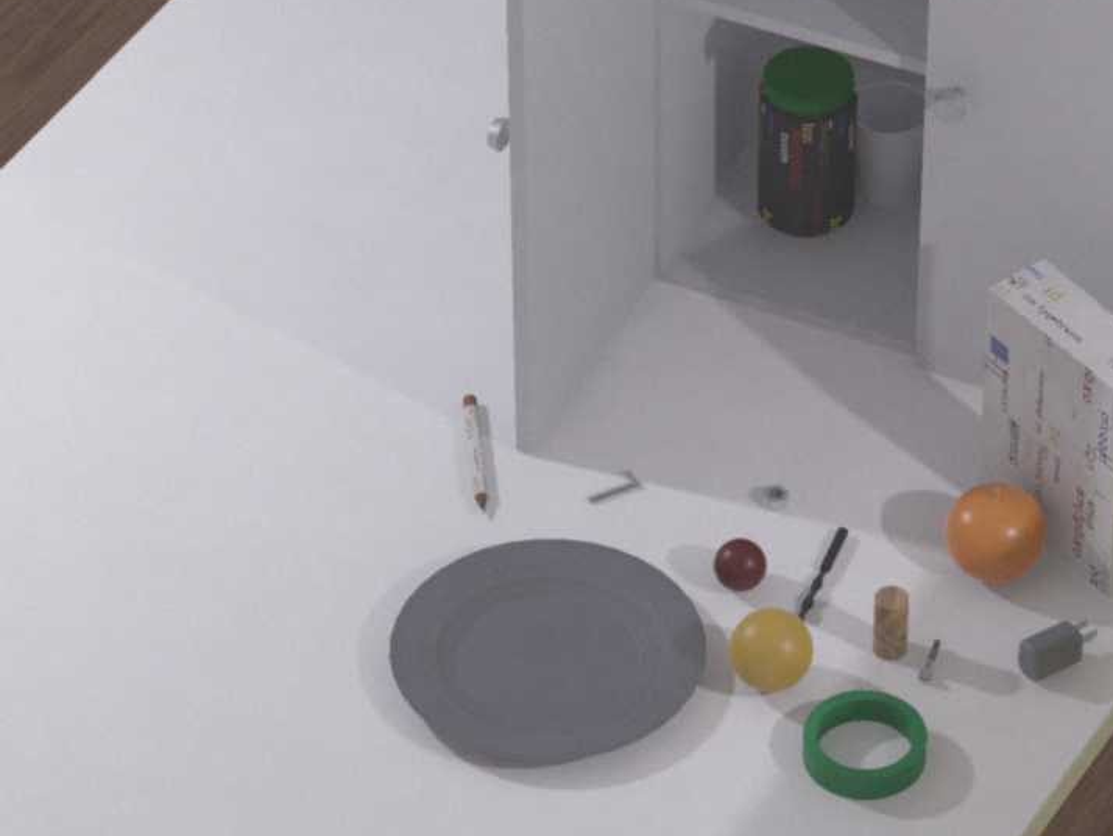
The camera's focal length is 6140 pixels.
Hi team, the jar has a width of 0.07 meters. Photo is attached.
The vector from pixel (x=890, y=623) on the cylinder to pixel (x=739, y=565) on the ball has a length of 0.12 meters.
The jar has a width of 0.07 meters.
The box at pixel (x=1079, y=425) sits 4.17 meters from the camera.
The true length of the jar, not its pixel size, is 0.14 meters.
